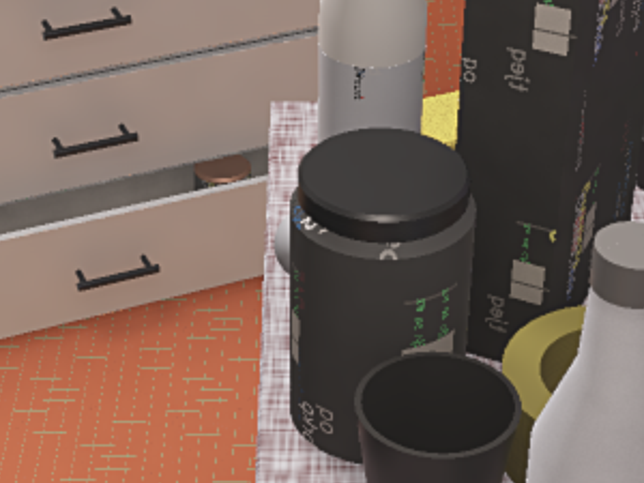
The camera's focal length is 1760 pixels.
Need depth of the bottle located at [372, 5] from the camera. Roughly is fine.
The bottle located at [372, 5] sits about 0.95 metres away.
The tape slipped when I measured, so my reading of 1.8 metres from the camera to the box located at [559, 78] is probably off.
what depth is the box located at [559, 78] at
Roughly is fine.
Roughly 0.83 metres from the viewpoint.
